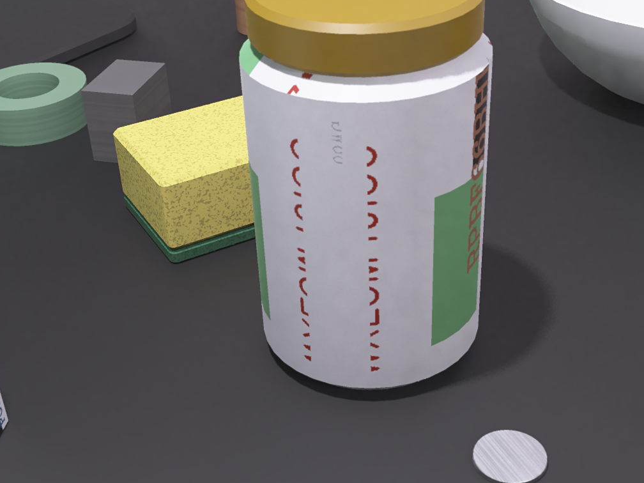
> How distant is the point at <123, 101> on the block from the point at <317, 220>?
19.2 centimetres
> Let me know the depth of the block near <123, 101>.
Looks like 45.3 centimetres.
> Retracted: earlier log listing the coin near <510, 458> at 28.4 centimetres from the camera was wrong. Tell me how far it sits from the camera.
Its depth is about 29.9 centimetres.
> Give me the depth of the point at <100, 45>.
Depth: 59.1 centimetres.
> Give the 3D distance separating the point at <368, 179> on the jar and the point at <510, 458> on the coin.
Just about 9.5 centimetres.
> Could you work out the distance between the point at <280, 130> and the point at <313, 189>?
I get 1.9 centimetres.
